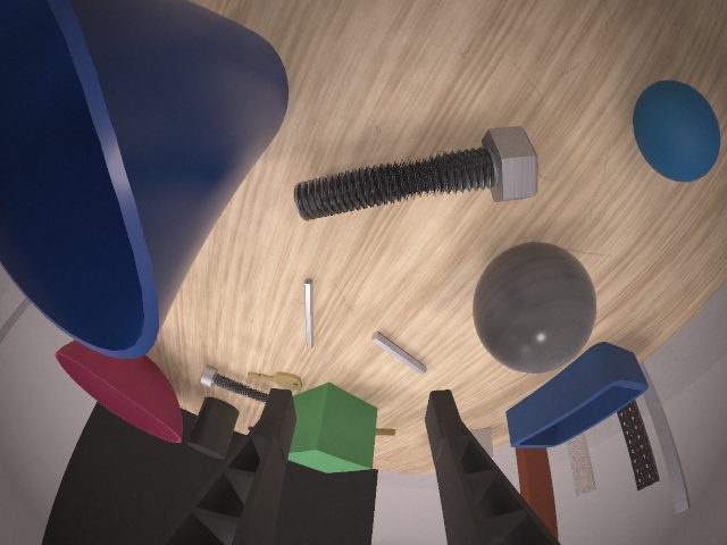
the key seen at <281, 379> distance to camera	222 mm
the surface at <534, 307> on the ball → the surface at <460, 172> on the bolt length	52 mm
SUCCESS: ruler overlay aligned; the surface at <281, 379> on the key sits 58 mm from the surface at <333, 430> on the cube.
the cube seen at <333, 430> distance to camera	192 mm
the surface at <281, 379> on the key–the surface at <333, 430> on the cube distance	58 mm
